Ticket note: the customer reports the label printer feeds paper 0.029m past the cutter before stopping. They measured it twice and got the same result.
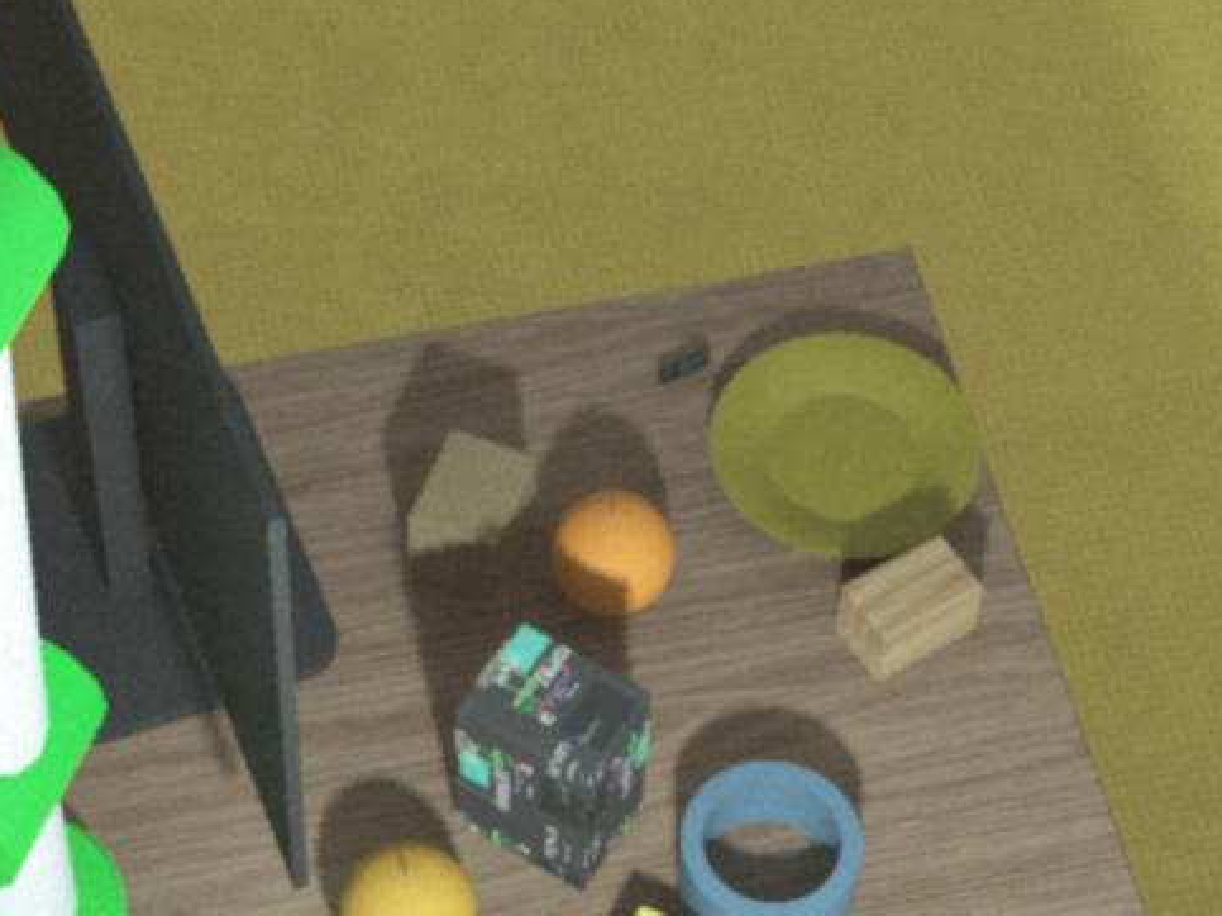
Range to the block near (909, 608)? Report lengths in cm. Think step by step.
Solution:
Real size ~ 8.1 cm
Edge pixels: (846, 641), (970, 573)
Size in the image = sqrt((970 - 846)**2 + (641 - 573)**2) = 141 px
Focal length ~ 3850 px
Depth = focal length * real size / size in the image = 3850 * 8.1 / 141 = 221.2 cm
